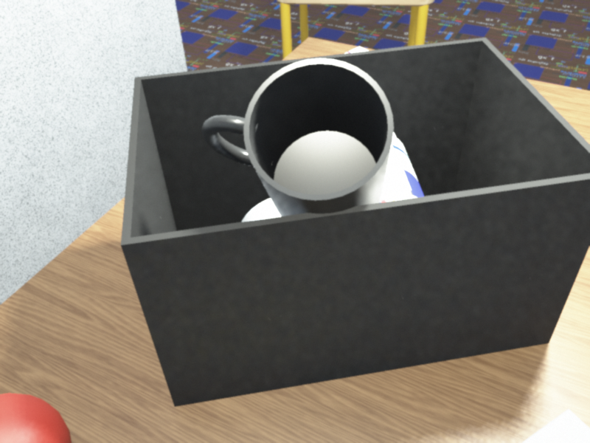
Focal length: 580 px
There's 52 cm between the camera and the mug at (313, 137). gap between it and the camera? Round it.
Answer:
52 cm
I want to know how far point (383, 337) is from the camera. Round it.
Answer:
approx. 52 cm
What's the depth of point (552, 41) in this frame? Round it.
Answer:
approx. 285 cm
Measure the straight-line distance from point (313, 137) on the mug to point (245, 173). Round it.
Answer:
approx. 17 cm
